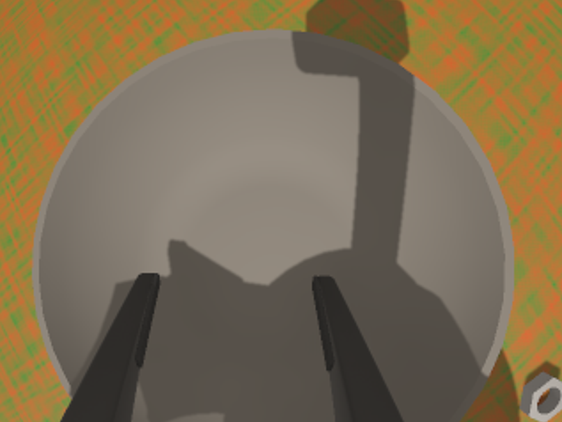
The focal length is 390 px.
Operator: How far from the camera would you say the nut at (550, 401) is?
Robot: Roughly 4.4 inches
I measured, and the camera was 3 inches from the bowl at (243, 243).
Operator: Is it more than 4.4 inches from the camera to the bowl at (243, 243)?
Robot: No
